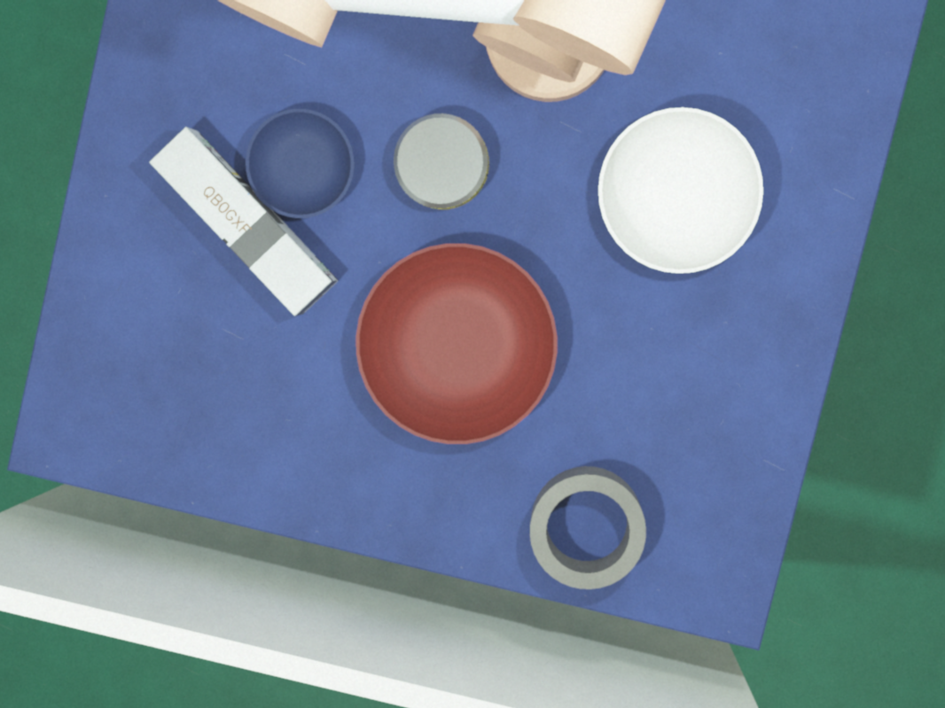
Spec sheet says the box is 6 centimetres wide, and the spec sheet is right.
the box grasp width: 6 centimetres
